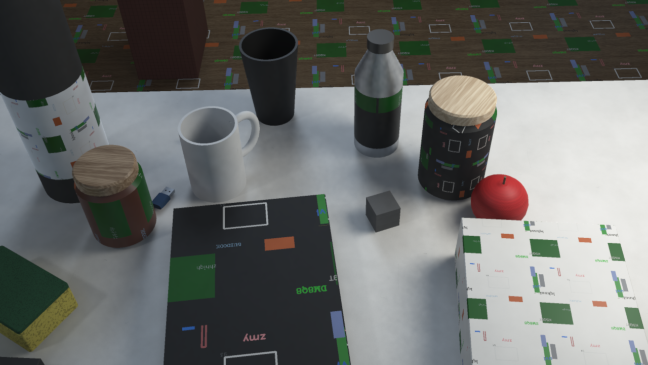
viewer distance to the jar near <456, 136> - 71.3 centimeters.
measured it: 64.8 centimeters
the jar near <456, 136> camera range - 64.8 centimeters.
